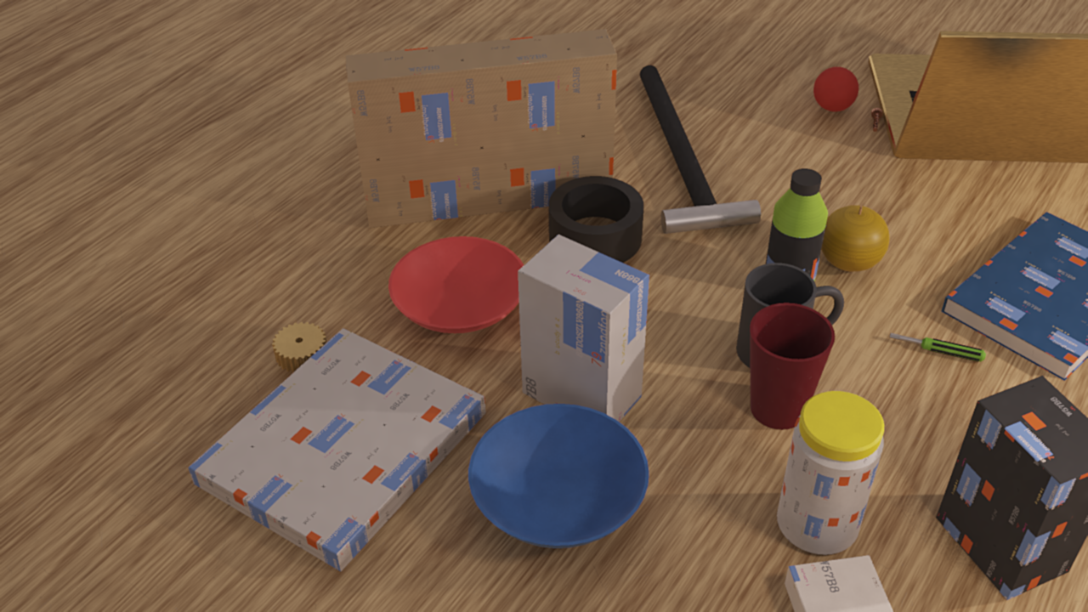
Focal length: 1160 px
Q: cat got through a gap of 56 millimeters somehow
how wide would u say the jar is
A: 69 millimeters.
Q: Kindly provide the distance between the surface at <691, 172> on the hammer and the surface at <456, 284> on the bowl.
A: 319 millimeters.
